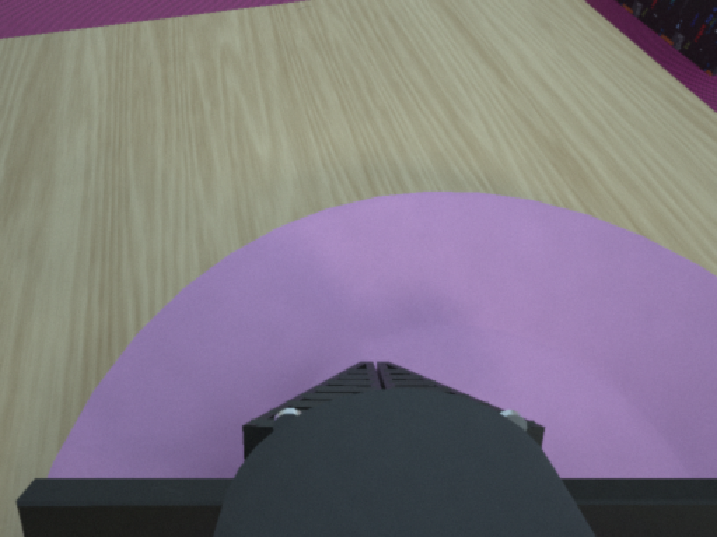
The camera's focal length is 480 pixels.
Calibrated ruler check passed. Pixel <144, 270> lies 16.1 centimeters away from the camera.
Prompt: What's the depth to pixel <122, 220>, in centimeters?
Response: About 17.5 centimeters

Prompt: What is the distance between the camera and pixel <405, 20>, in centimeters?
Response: About 26.3 centimeters

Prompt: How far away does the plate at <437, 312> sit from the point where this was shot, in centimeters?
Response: About 14.5 centimeters

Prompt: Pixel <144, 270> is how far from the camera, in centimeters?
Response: 16.1 centimeters

